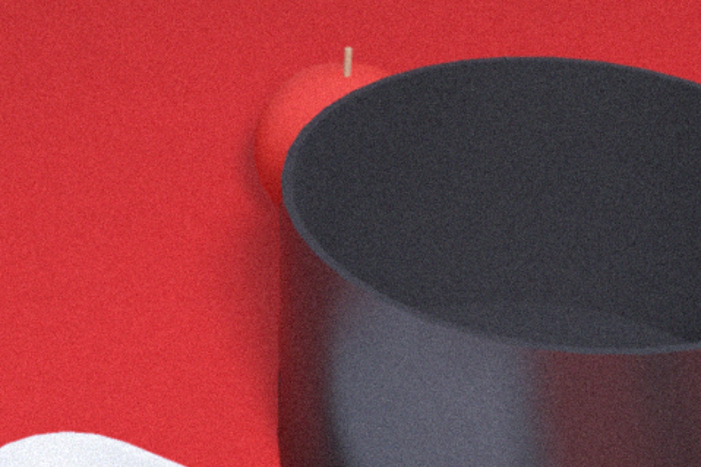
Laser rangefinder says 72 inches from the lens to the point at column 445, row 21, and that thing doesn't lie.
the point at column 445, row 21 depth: 72 inches
